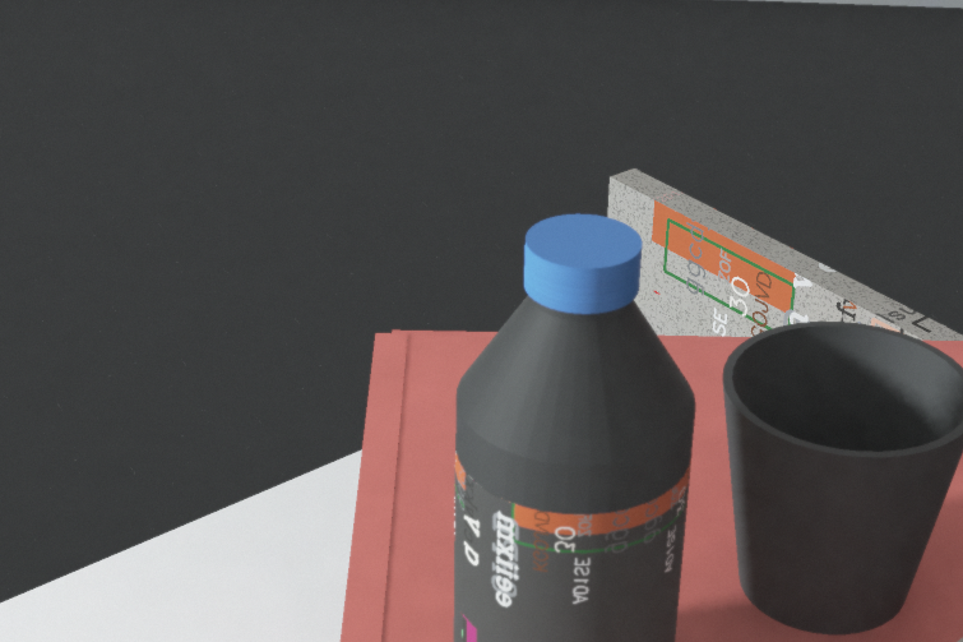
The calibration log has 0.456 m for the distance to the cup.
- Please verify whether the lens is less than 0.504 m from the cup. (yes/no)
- Yes.
